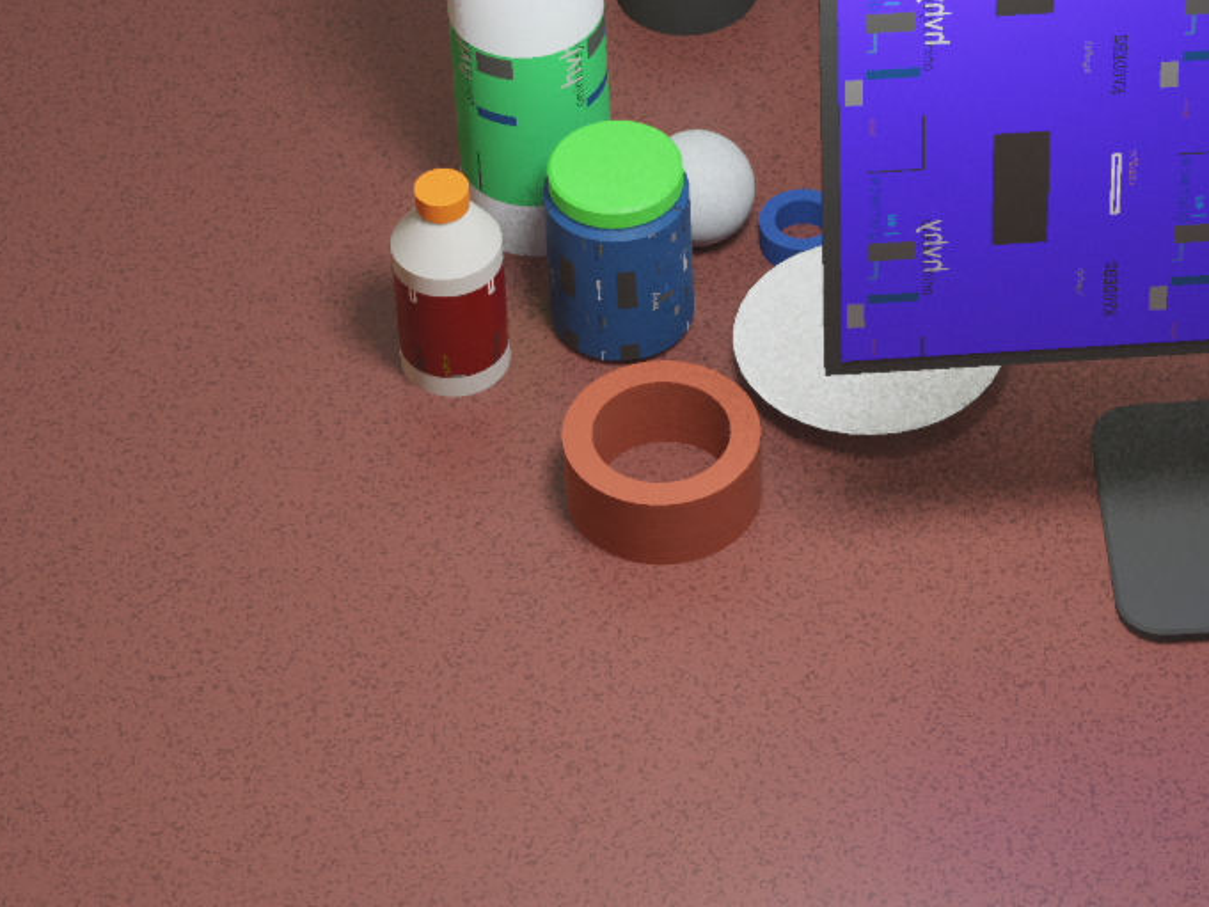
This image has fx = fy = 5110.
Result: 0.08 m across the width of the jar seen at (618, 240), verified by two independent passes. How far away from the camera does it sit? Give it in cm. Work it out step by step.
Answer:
Real size = 8.0 cm (as stated)
Endpoints: (547, 243), (690, 237)
Size in the image = √((690 − 547)² + (243 − 237)²) = 143 px
Depth = focal length × real size ÷ size in the image = 5110 × 8.0 ÷ 143 = 285.9 cm
